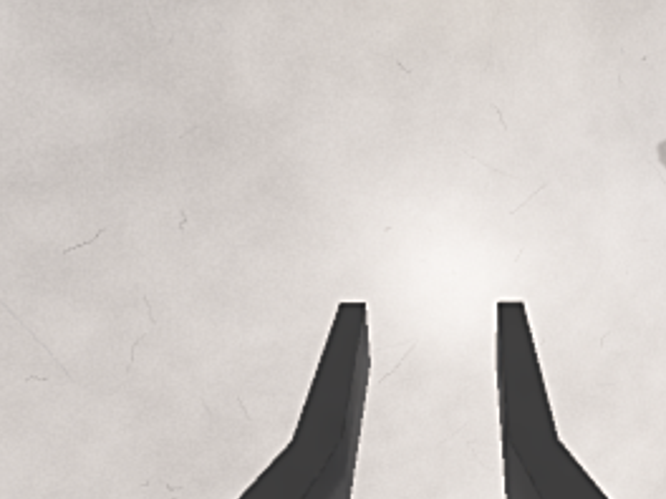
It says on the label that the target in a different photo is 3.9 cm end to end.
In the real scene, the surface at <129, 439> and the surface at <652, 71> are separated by 19.6 cm, point to point.
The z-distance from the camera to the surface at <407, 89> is 19.9 cm.
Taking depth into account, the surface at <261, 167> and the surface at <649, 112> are 12.5 cm apart.
